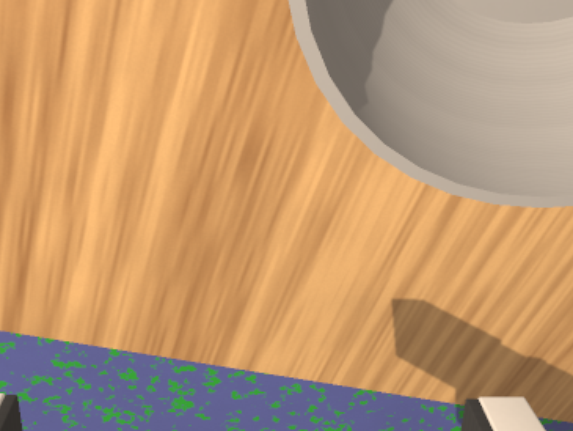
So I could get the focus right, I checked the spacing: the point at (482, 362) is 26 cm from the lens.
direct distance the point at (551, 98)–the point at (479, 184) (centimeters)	3.2
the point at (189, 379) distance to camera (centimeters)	25.7
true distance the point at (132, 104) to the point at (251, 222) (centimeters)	5.1
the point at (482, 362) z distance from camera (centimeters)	26
